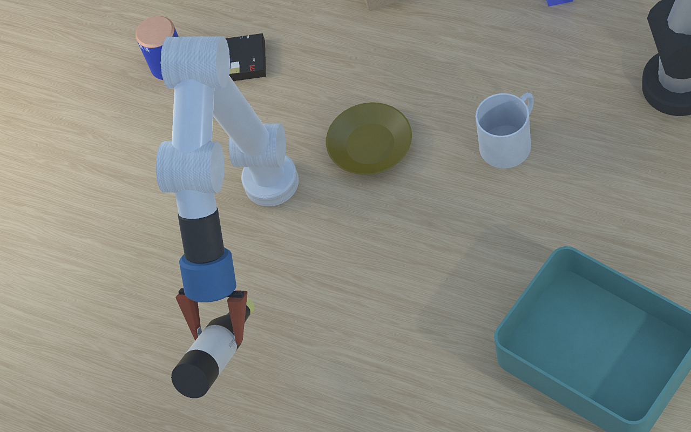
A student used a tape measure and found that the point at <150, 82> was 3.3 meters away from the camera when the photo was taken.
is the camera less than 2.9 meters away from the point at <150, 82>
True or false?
False
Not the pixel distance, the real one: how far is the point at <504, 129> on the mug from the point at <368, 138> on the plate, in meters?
0.31
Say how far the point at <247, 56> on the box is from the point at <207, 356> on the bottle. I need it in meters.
0.94
